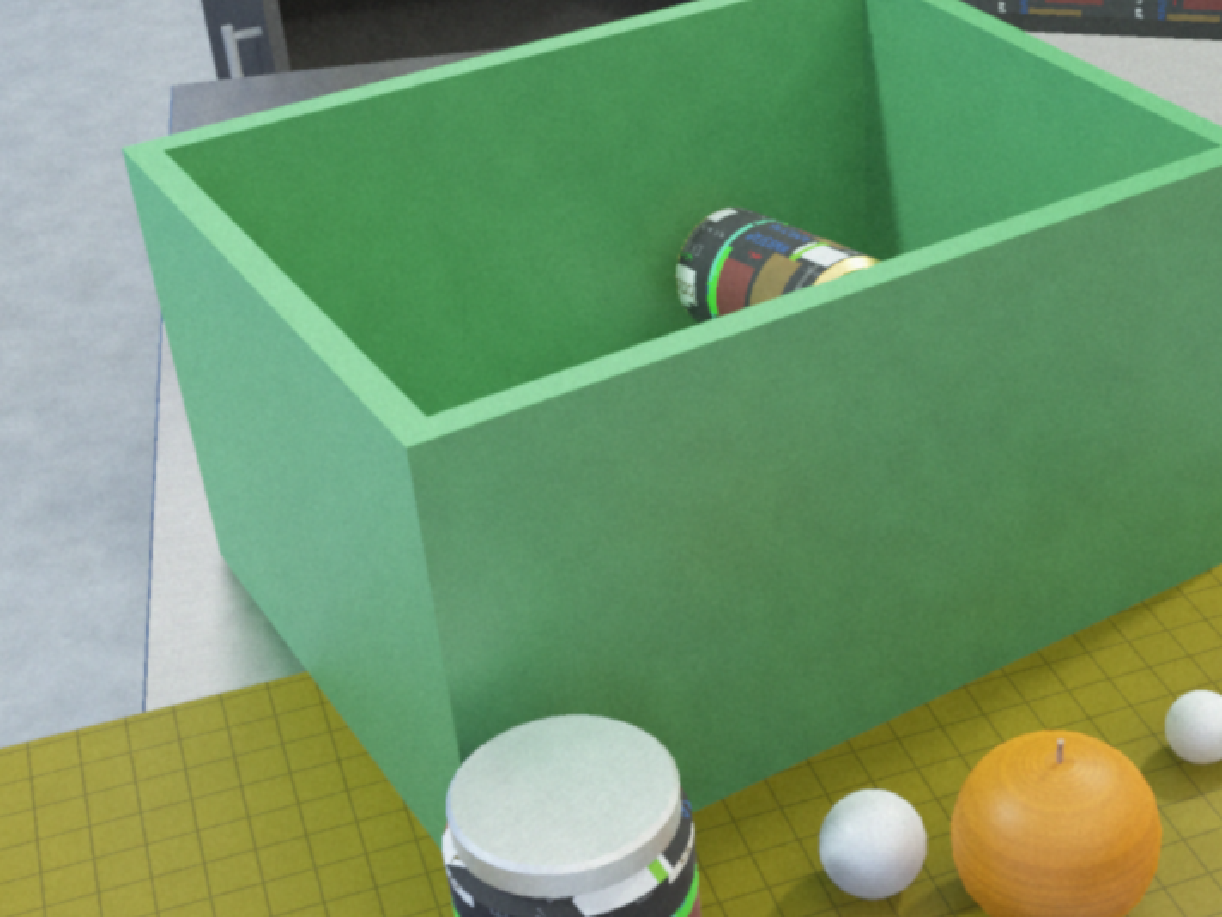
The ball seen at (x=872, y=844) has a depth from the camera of 784 millimeters.
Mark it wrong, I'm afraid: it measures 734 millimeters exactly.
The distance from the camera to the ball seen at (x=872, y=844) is 734 millimeters.
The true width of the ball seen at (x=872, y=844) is 39 millimeters.
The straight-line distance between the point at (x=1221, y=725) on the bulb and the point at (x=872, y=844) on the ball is 157 millimeters.
